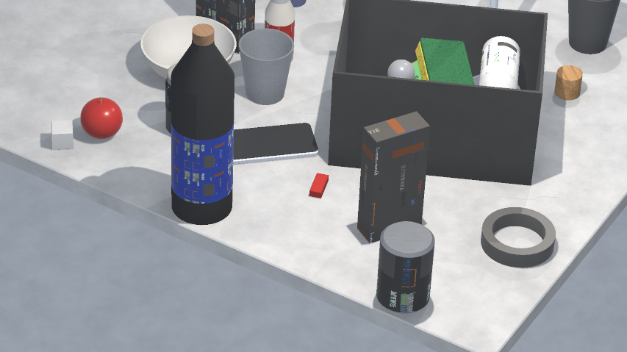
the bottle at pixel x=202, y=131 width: 0.3 feet
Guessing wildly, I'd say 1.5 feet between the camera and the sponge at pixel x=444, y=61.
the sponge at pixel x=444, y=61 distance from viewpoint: 11.1 feet
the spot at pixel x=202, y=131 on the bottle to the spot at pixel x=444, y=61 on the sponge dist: 1.4 feet
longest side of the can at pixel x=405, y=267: 0.4 feet
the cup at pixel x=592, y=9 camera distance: 11.8 feet
